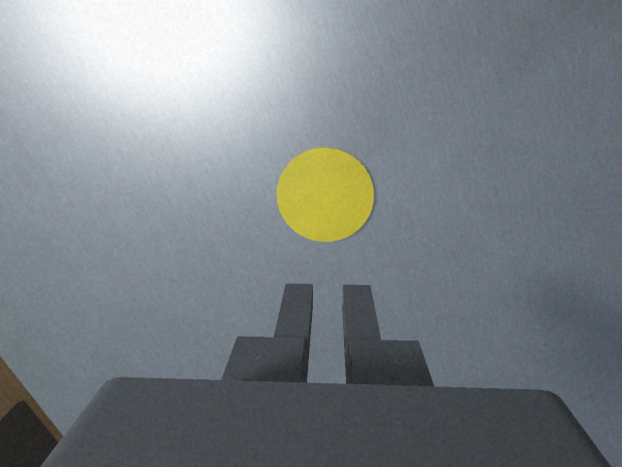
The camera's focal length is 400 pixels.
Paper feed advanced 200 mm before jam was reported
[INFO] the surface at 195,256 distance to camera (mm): 416
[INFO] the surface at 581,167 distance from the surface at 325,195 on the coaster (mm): 230
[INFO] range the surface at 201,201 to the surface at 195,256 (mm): 61
